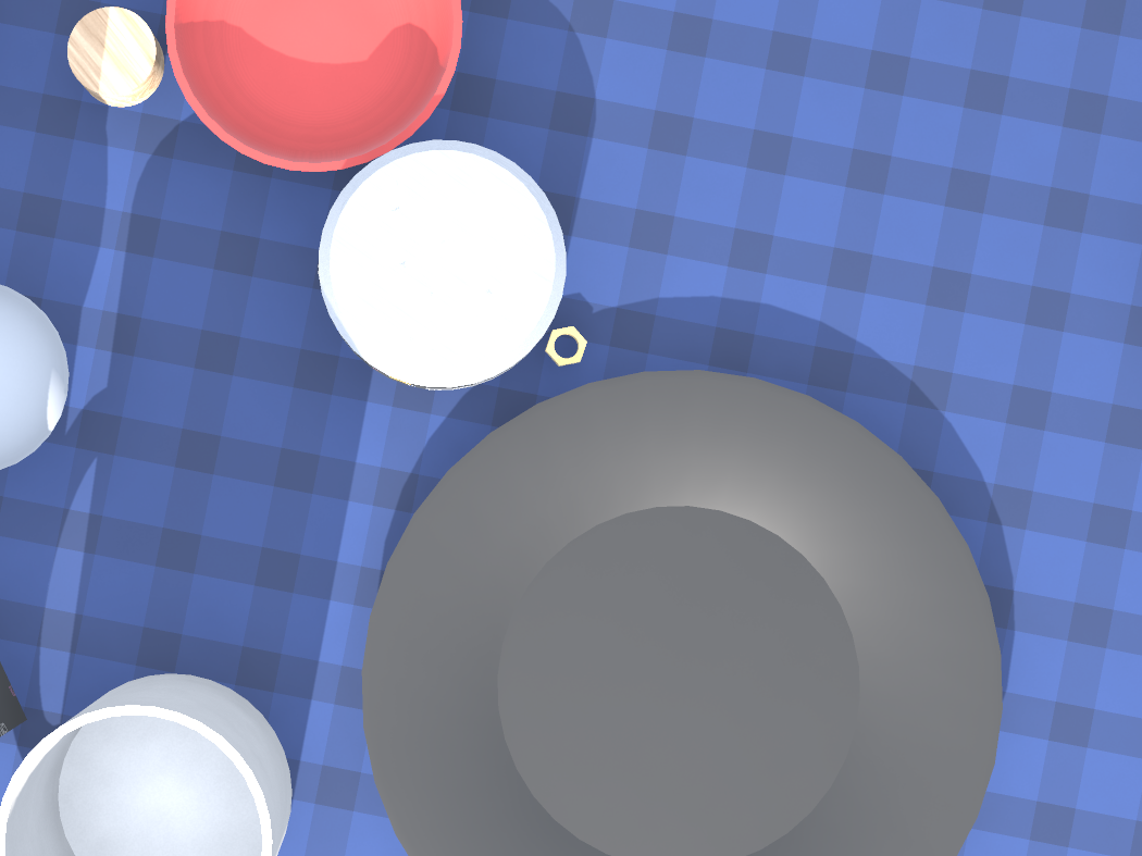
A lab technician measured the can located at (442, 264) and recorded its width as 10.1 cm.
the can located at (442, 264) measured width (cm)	10.1
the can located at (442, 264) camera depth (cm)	95.7
